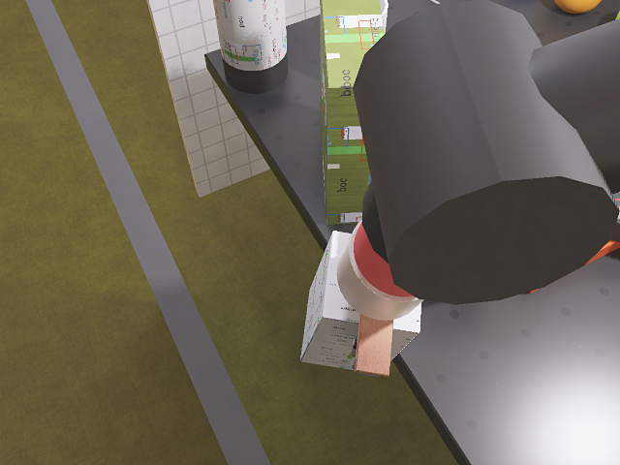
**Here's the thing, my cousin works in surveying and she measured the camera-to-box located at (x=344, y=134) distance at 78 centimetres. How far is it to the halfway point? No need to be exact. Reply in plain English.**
That comes to 39 centimetres.

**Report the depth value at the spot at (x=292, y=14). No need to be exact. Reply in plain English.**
The spot at (x=292, y=14) sits 159 centimetres from the camera.

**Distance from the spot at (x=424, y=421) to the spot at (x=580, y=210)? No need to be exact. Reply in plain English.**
Measured point to point, the spot at (x=580, y=210) and the spot at (x=424, y=421) are 134 centimetres apart.

